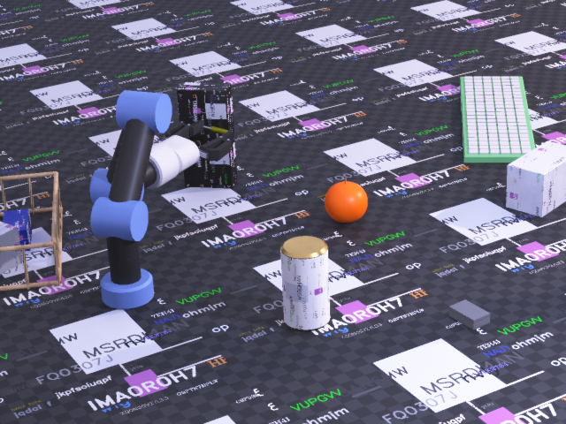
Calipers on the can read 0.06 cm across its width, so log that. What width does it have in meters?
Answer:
I think there's been a mix-up: it looks like 0.06 m, not 0.06 cm.
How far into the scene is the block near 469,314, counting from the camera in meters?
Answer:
1.81 m.
